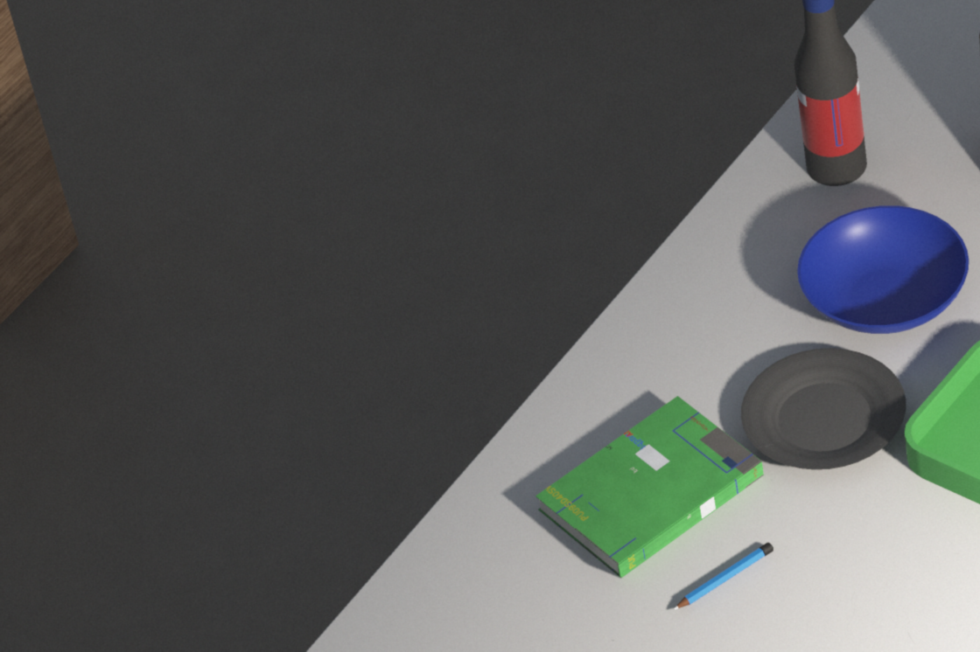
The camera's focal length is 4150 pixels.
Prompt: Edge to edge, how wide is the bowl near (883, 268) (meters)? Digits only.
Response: 0.16

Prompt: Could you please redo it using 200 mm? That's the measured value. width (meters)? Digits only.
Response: 0.2

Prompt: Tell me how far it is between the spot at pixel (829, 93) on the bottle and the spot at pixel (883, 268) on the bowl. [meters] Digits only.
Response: 0.22

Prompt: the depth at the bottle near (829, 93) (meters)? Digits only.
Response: 4.92

